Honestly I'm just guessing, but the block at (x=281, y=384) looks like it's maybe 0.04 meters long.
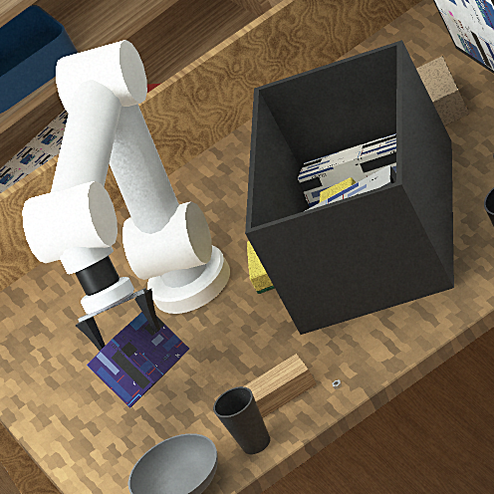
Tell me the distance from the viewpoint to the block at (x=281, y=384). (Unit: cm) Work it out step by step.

Actual size ≈ 9.2 cm
Edge pixels: (256, 400), (307, 368)
Size in pixels = √((307 - 256)² + (400 - 368)²) = 60 px
Focal length ≈ 3420 px
Distance = focal length × actual size / size in pixels = 3420 × 9.2 / 60 = 524.4 cm
